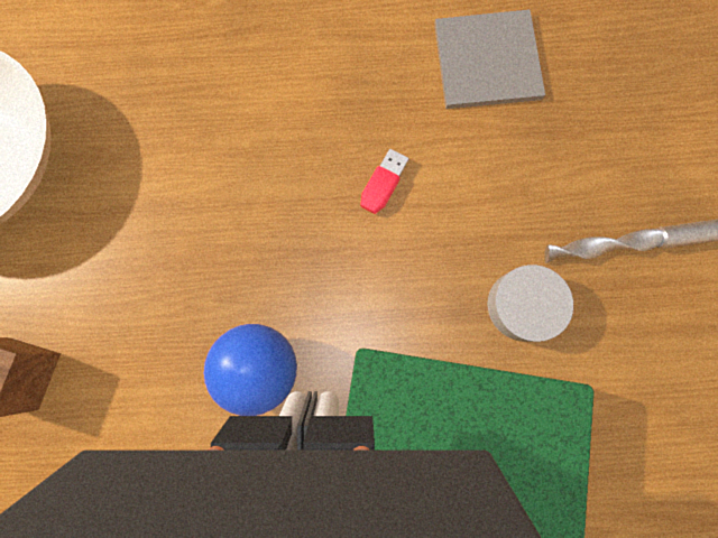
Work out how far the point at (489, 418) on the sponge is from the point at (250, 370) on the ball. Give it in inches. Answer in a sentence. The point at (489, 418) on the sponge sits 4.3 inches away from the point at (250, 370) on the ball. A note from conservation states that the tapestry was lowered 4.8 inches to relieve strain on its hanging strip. Measured point to point, the point at (489, 418) on the sponge and the point at (250, 370) on the ball are 4.3 inches apart.
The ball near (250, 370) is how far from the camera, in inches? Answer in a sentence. Seen from the camera, the ball near (250, 370) lies at a depth of 7.5 inches.
